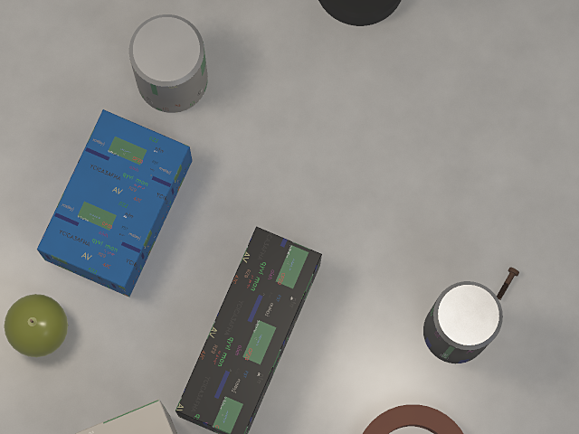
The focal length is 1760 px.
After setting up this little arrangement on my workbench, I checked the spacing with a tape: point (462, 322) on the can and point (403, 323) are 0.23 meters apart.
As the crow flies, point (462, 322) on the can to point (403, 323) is 0.23 meters.
